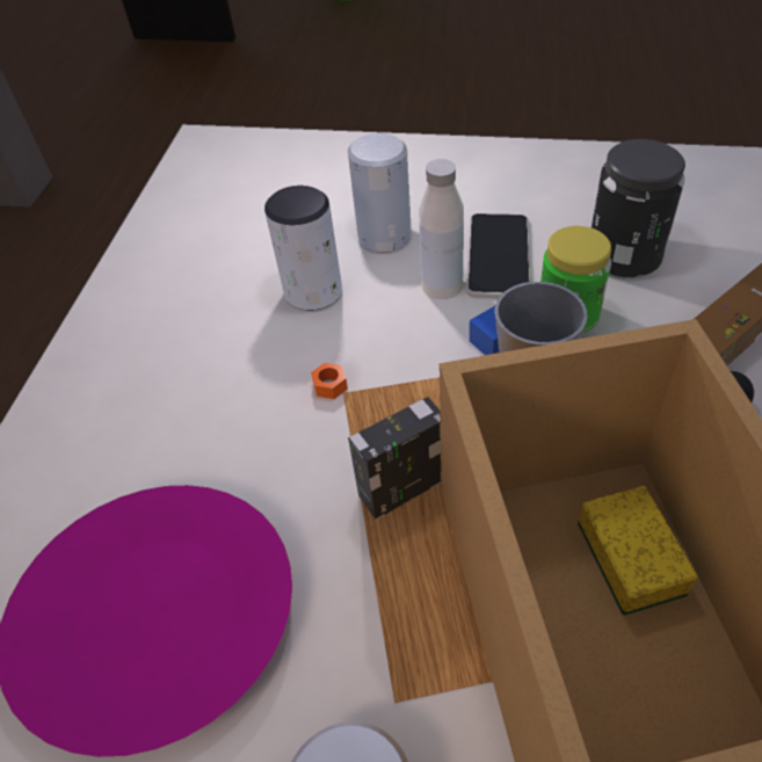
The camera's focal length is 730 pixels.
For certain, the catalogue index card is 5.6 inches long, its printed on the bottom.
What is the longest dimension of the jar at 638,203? Roughly 5.8 inches at its longest.
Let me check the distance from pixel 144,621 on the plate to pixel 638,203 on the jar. About 24.1 inches.
